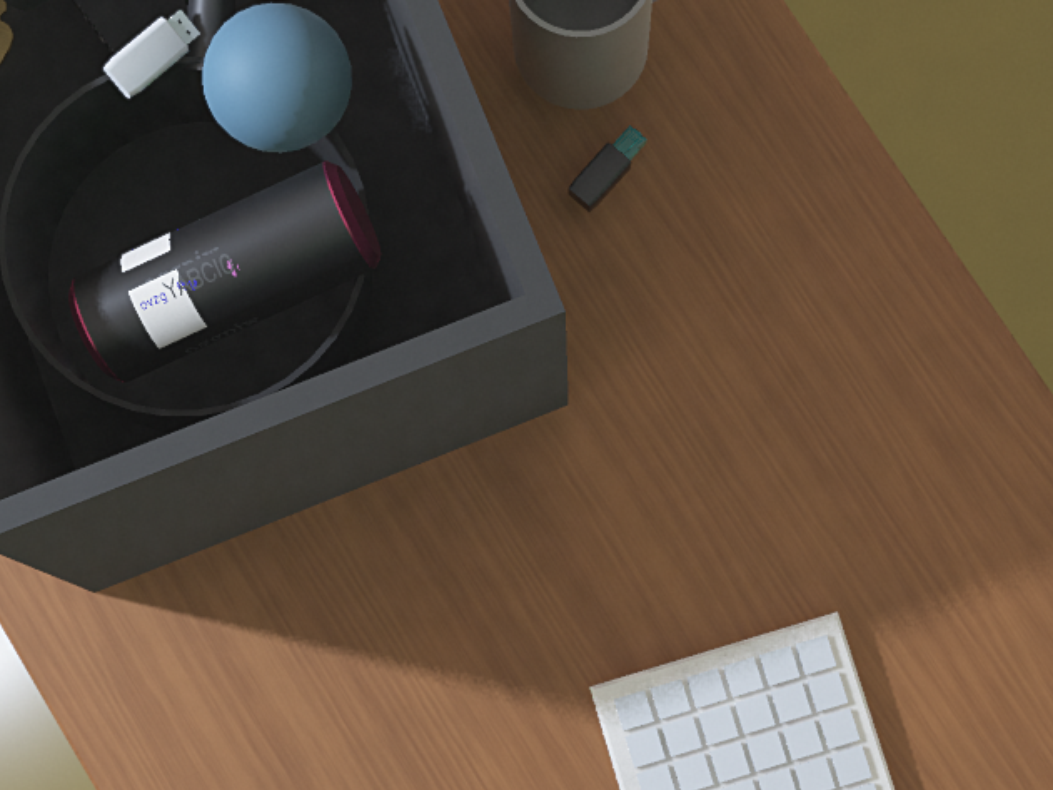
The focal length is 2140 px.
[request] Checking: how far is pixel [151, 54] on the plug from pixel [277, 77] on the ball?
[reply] Looks like 8.6 cm.
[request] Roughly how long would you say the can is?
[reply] It measures roughly 13.7 cm.
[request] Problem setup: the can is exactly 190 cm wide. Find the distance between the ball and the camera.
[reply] It's about 93.5 cm away.
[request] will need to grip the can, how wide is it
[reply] Roughly 5.2 cm. The 190 cm figure must have the wrong number or unit.
